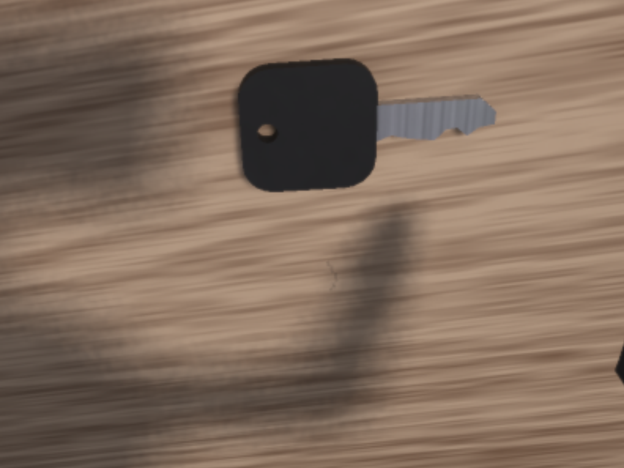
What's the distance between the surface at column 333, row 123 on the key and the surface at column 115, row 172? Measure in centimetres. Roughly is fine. Straight line: 5 cm.
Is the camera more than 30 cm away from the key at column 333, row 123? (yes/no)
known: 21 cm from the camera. No.
